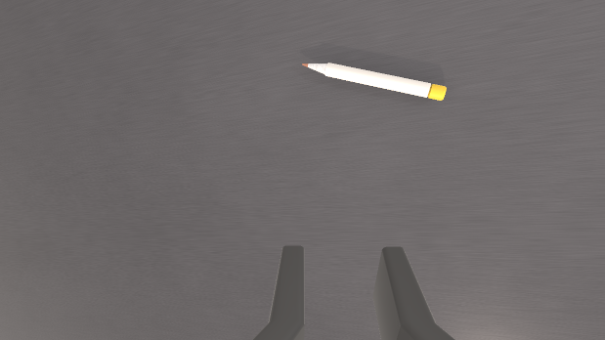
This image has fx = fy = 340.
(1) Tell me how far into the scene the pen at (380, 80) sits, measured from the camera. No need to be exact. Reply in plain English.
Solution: Maybe 22cm.
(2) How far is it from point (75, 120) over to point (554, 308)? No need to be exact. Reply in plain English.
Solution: Roughly 43cm in a straight line.
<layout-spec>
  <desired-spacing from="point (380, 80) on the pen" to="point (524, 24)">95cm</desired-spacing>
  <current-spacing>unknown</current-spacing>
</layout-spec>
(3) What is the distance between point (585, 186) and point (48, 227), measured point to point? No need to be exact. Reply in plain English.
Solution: About 51cm.
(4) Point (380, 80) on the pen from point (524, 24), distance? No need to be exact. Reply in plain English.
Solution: roughly 8cm
